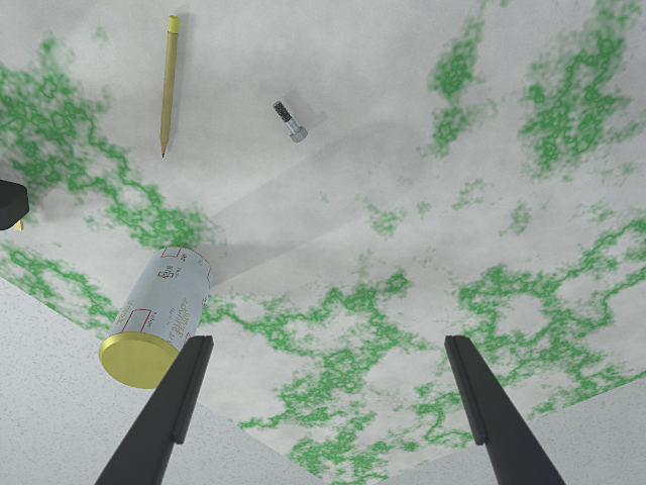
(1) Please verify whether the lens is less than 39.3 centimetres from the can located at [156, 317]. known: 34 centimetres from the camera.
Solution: yes
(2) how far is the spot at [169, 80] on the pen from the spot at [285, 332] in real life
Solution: about 29.3 centimetres
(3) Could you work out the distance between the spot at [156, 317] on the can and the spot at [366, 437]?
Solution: about 40.1 centimetres
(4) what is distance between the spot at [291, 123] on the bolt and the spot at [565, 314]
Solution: about 37.4 centimetres
